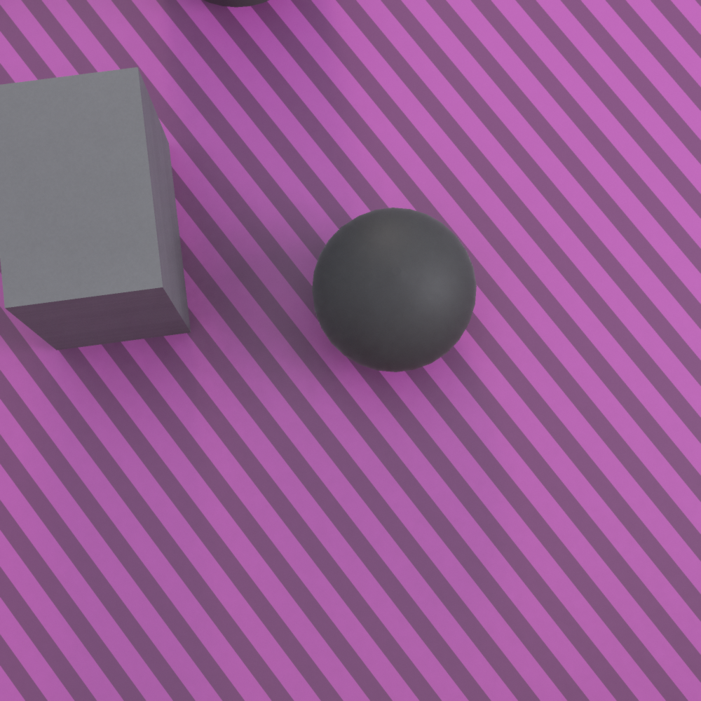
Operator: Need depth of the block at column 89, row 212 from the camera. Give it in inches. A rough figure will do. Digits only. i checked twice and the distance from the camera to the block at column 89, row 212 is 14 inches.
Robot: 14
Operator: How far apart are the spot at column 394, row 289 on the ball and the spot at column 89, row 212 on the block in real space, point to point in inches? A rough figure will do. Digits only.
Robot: 3
